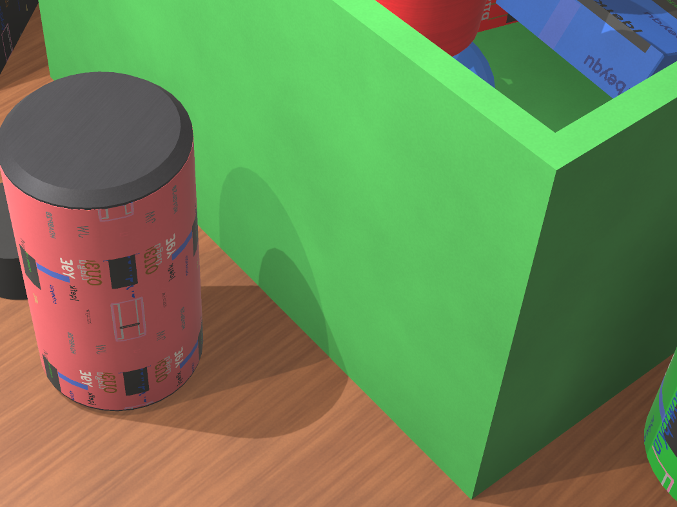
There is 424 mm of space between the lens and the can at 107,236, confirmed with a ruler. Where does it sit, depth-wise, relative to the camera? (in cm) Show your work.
Distance ≈ 42.4 cm, as given
Answer: 42.4 cm
